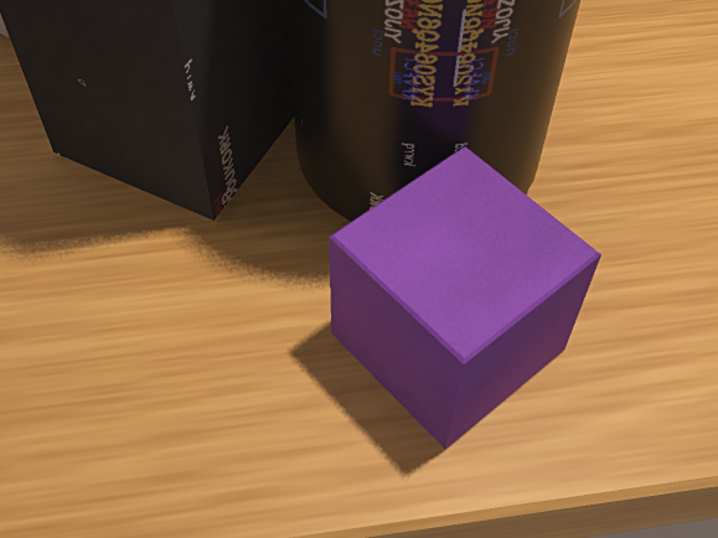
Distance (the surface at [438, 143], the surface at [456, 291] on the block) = 4.5 centimetres
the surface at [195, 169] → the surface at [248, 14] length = 4.5 centimetres
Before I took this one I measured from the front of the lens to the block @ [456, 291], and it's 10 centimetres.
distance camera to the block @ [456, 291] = 10 centimetres
